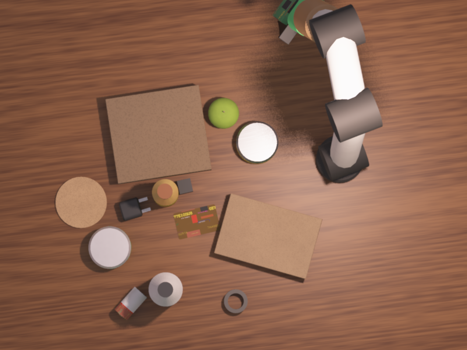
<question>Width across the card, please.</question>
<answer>0.05 m</answer>
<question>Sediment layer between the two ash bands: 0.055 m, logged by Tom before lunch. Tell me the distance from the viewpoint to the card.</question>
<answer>3.67 m</answer>
